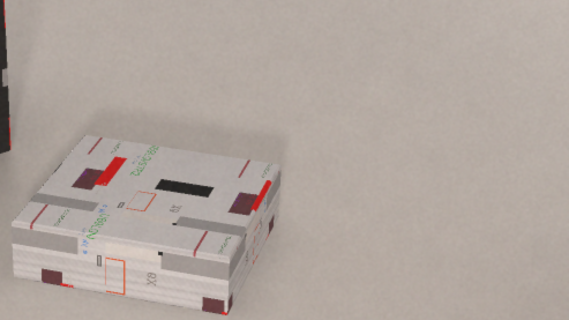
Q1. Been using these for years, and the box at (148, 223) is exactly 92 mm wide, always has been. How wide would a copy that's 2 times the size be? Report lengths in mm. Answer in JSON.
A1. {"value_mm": 184}

